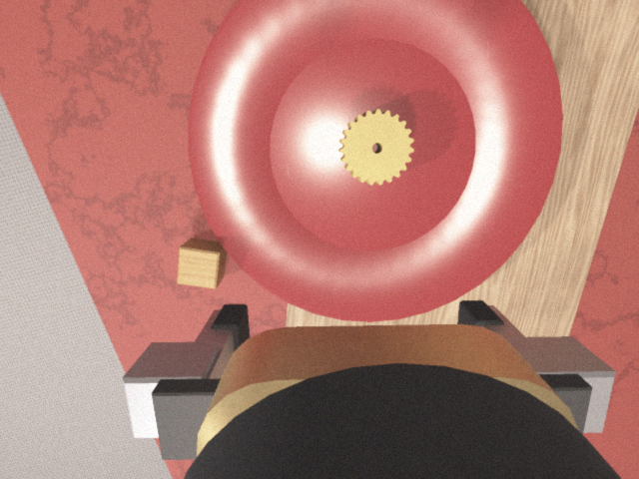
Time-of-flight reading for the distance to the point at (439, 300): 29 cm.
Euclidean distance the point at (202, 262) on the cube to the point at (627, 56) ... 33 cm.
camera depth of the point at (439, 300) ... 29 cm.
